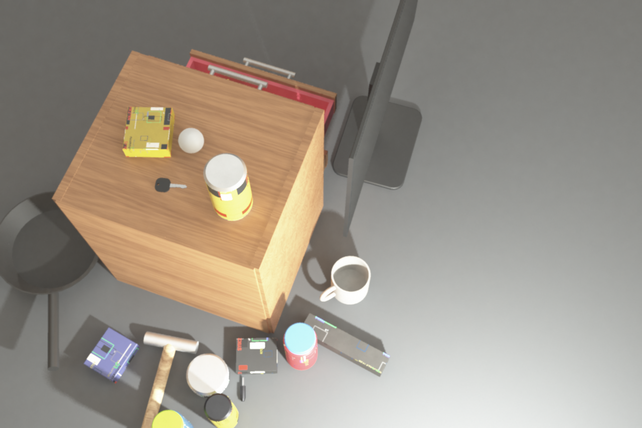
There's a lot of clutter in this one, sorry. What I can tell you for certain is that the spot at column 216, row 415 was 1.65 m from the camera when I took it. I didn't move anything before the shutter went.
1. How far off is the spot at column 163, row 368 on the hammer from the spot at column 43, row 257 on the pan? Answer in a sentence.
A straight line from the spot at column 43, row 257 on the pan to the spot at column 163, row 368 on the hammer would be 0.44 m long.
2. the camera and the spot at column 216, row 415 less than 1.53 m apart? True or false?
False
